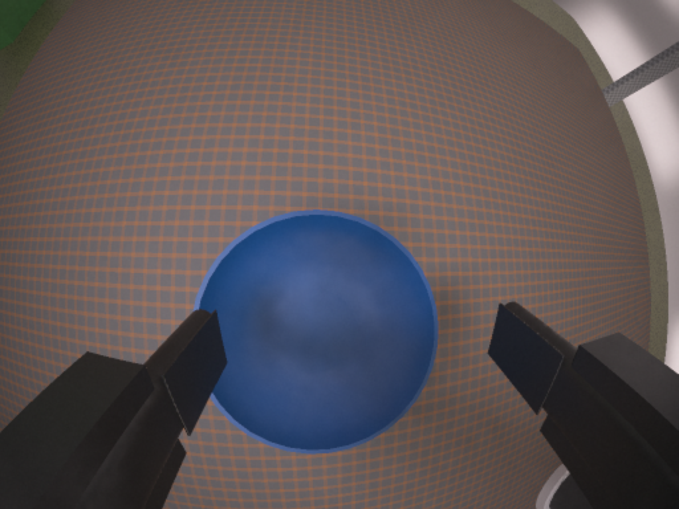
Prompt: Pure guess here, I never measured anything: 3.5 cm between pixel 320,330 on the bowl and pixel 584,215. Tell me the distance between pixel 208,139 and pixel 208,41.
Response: 12.7 cm.

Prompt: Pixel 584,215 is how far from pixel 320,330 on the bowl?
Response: 38.6 cm.

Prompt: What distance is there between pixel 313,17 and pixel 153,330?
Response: 34.1 cm.

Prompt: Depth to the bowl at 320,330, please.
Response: 18.7 cm.

